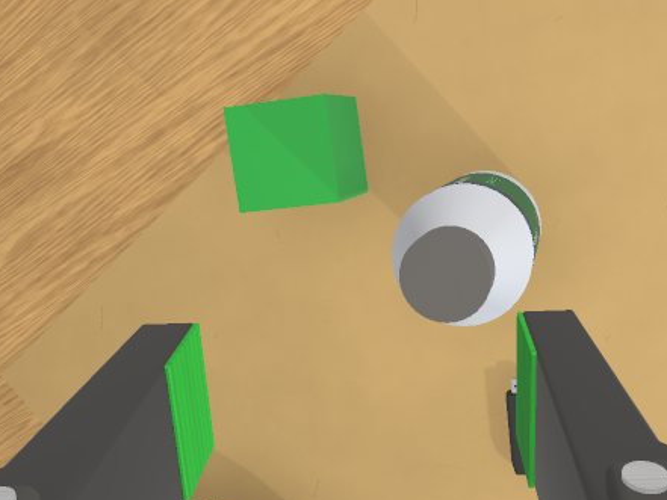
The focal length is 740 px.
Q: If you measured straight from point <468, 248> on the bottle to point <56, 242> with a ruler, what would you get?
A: 26.5 cm.
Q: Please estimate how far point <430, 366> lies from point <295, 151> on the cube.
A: 12.6 cm.
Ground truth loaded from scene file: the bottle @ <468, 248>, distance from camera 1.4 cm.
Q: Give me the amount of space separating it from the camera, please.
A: That 1.4 cm doesn't fit this picture. I'd estimate 22.9 cm.
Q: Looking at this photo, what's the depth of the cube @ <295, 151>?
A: 31.6 cm.
